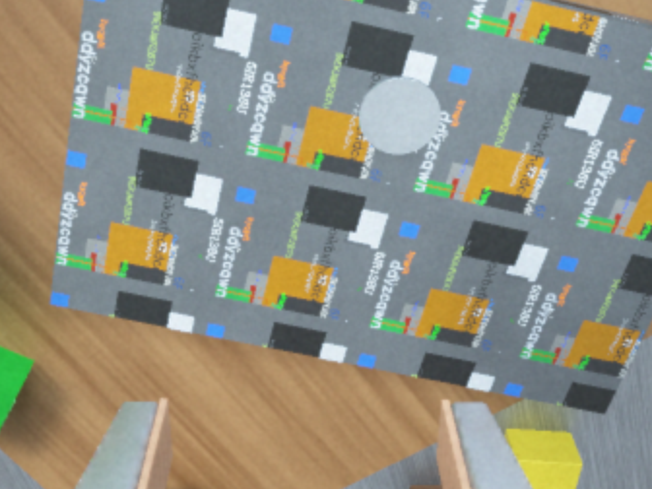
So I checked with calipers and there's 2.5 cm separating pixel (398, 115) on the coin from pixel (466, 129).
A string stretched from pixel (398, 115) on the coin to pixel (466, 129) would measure 2.5 cm.
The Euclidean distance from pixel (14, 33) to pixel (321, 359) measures 17.7 cm.
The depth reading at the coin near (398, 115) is 27.2 cm.
